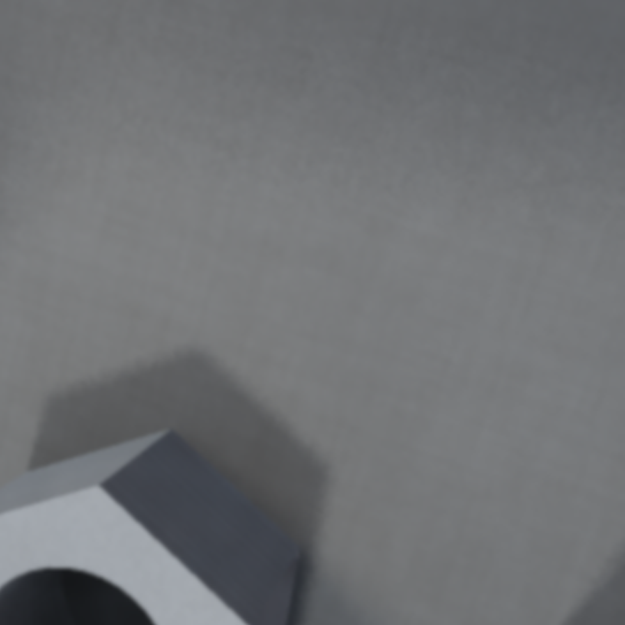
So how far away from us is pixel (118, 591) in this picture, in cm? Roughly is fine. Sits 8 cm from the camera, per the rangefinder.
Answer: 8 cm
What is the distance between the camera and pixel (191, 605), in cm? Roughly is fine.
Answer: 6 cm
